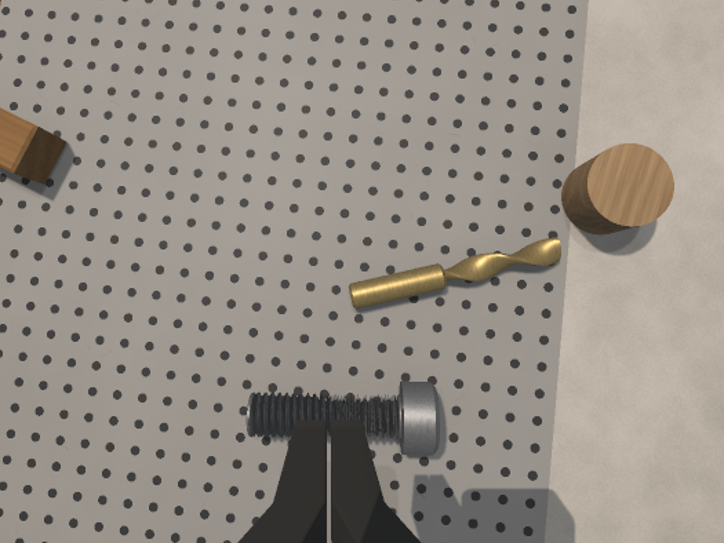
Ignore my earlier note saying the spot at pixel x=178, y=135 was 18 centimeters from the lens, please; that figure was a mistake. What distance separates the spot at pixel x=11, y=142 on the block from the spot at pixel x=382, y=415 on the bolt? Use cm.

21 centimeters

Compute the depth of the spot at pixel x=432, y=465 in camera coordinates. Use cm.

25 centimeters

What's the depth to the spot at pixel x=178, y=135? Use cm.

26 centimeters

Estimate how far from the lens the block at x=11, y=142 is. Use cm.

23 centimeters

